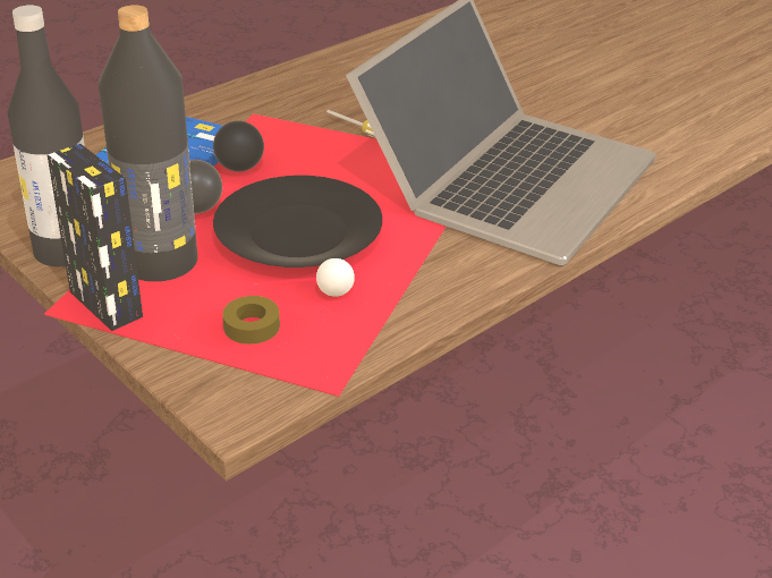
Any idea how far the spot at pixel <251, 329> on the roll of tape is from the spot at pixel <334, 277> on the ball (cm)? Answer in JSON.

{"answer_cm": 11.5}

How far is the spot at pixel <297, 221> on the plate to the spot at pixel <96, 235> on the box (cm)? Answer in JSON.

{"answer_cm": 31}

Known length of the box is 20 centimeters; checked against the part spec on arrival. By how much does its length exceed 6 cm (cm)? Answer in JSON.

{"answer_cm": 14}

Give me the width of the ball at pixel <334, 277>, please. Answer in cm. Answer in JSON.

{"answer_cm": 4.2}

